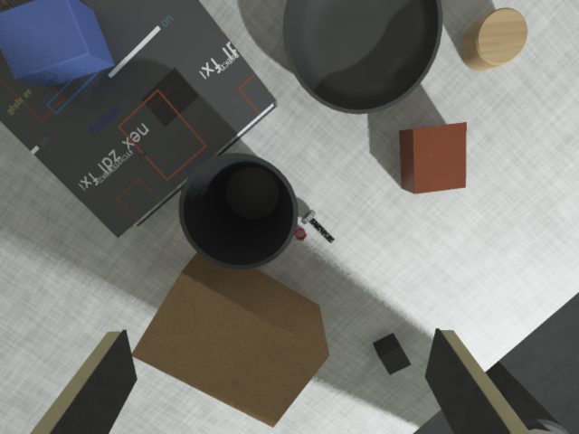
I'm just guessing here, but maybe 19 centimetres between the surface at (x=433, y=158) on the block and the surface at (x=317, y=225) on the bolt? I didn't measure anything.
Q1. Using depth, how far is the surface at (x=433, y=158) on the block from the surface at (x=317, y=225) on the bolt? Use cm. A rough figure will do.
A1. 11 centimetres.

